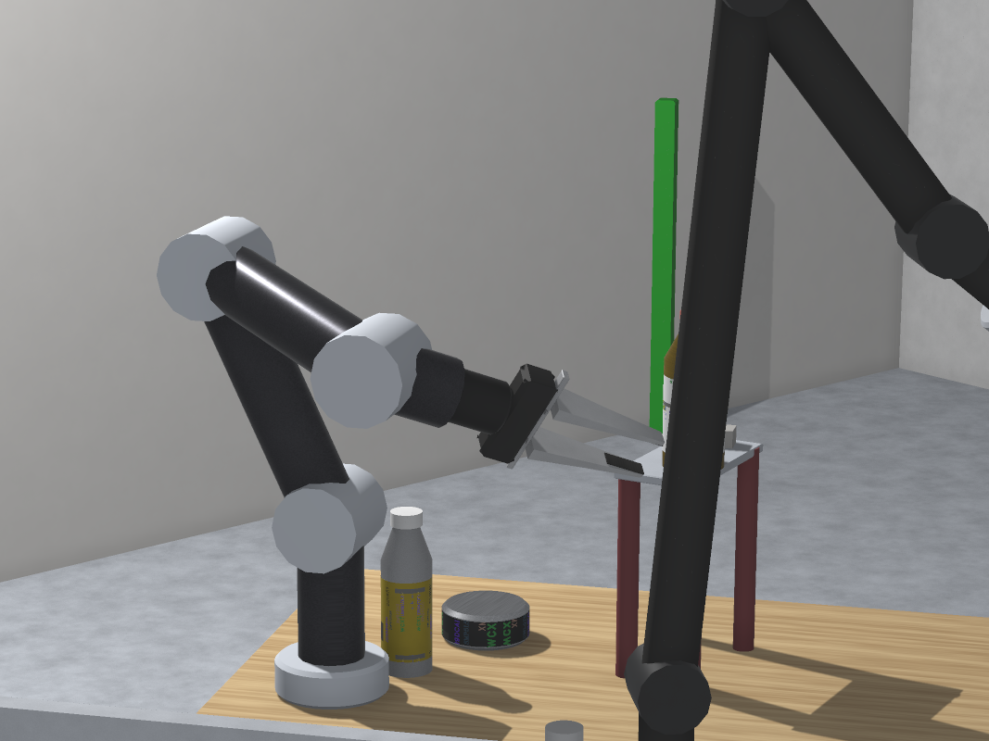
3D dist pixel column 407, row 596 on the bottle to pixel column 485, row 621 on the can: 0.11 m
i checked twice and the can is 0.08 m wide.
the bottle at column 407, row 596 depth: 2.55 m
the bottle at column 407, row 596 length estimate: 0.15 m
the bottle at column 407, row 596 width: 0.05 m
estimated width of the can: 0.08 m
